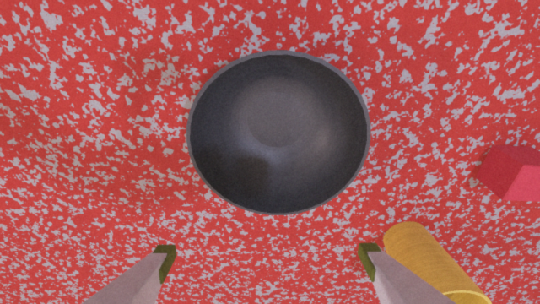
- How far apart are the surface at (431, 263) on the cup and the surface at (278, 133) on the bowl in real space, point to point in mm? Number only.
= 213
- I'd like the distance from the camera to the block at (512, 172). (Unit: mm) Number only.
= 259
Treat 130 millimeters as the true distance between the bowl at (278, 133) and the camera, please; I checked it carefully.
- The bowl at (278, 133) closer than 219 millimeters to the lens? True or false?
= True.
